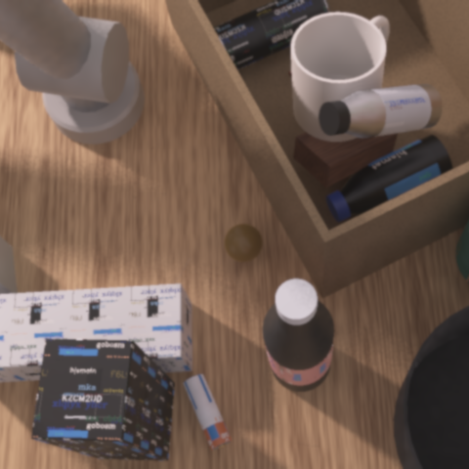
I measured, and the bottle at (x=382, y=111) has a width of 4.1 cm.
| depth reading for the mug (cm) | 78.3 |
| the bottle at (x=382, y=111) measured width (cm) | 4.1 |
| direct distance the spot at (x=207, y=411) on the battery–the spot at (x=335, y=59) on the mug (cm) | 37.1 |
